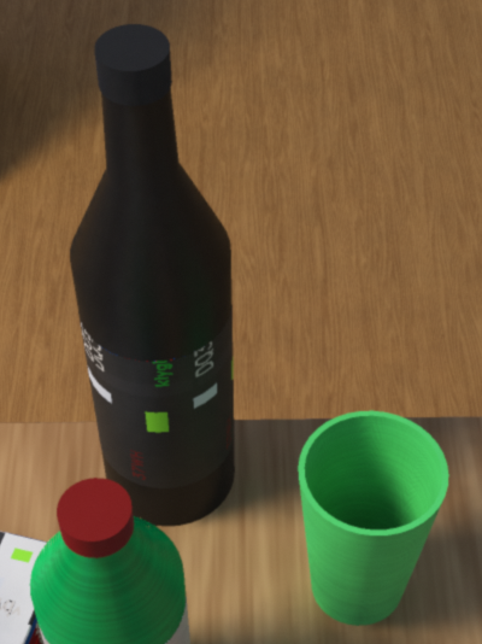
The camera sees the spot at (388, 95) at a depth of 1984 millimetres.
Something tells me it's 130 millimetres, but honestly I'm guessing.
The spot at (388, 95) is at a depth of 1984 millimetres.
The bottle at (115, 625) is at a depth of 509 millimetres.
